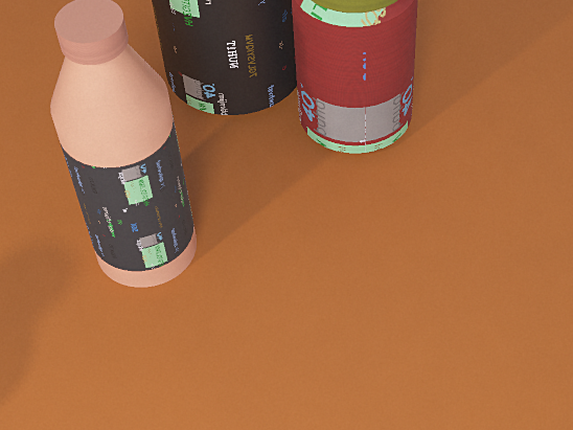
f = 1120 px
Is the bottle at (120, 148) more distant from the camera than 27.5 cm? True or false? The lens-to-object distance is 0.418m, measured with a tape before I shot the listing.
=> true
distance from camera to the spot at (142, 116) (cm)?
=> It's 41.6 cm away.
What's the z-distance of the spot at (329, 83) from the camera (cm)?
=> It's 49 cm away.
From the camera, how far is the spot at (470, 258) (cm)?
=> That's 48.7 cm.
